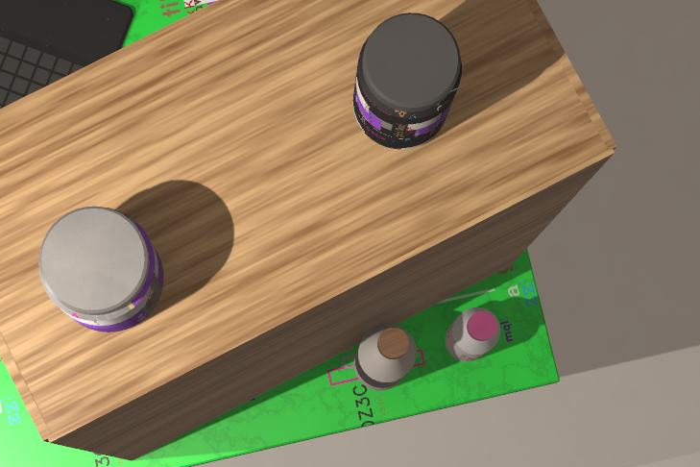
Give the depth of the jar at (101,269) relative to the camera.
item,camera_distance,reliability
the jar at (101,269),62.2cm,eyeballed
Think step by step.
Actual size: about 9.8 cm
Edge pixels: (55, 222), (147, 314)
Apparent size = sqrt((147 - 55)^2 + (314 - 222)^2) = 130 px
Focal length: about 1440 px
Distance from the camera = focal length * actual size / apparent size = 1440 * 9.8 / 130 = 108.6 cm
